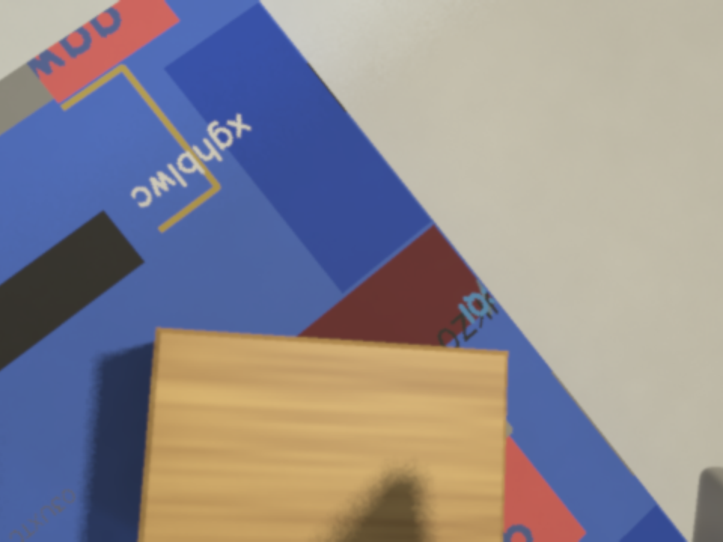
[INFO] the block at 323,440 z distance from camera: 16.9 cm
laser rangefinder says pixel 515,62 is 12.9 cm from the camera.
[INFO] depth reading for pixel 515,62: 12.9 cm
